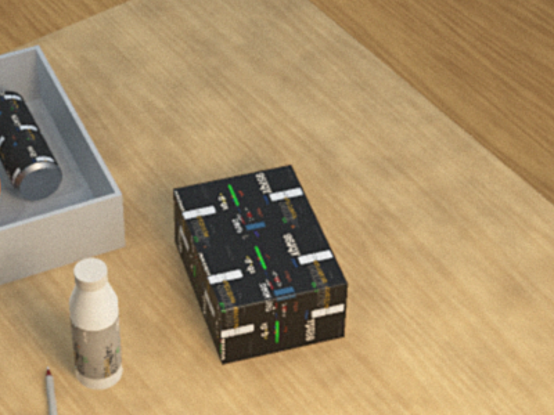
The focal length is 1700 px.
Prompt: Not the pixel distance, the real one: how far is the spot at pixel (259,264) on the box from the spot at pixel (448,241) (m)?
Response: approximately 0.24 metres

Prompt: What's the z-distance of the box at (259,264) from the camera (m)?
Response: approximately 1.63 metres

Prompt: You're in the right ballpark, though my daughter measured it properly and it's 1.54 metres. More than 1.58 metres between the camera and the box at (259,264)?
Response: no

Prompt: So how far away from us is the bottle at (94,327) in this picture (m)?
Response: approximately 1.47 metres

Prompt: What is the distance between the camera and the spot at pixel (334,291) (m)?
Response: approximately 1.53 metres

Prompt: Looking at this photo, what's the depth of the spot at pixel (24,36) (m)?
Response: approximately 3.16 metres

